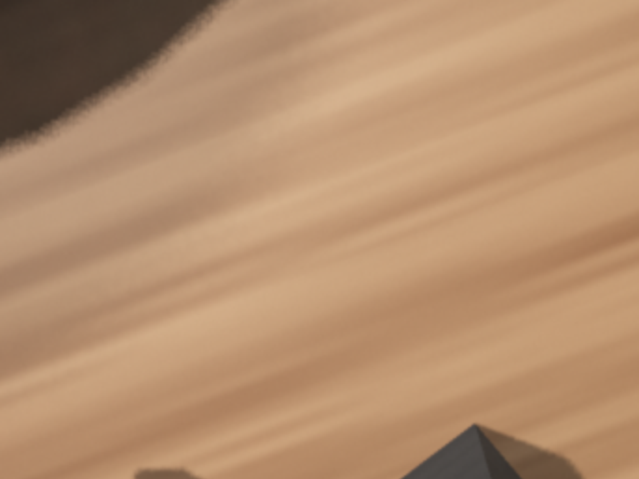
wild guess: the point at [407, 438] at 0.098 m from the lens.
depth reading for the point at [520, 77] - 0.115 m
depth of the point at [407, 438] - 0.125 m
